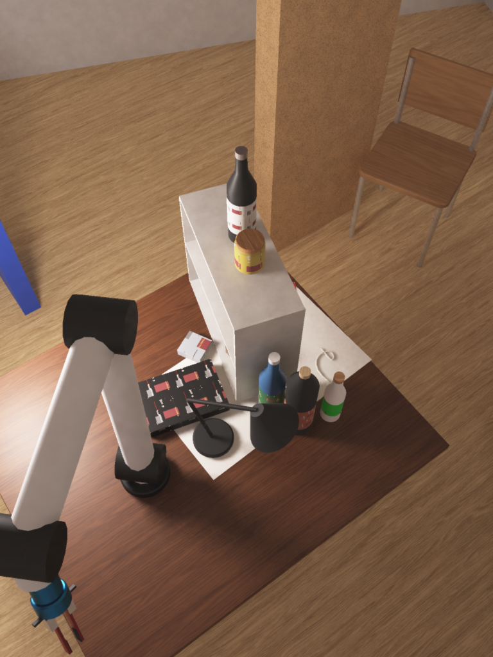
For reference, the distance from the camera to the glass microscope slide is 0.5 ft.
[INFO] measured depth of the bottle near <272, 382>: 5.8 ft
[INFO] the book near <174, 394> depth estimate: 6.4 ft
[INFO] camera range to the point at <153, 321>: 7 ft
